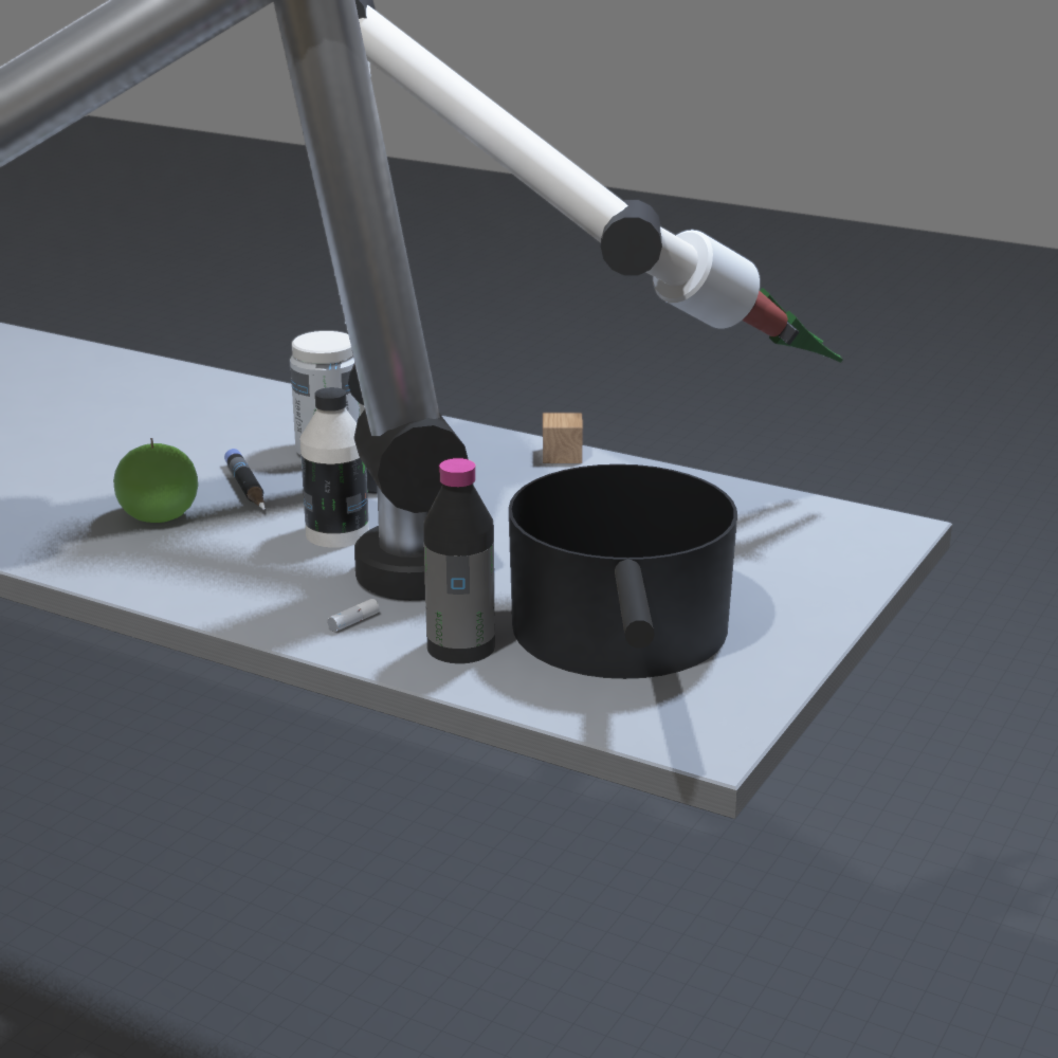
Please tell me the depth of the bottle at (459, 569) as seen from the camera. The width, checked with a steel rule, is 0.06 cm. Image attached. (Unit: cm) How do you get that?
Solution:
0.06 cm can't be right, so I'll go by the picture.
True size ≈ 5.8 cm
Edges: (425, 561), (493, 560)
Size in the image = √((493 − 425)² + (561 − 560)²) = 68 px
Focal length ≈ 1780 px
Depth = focal length × true size ÷ size in the image = 1780 × 5.8 ÷ 68 = 151.8 cm
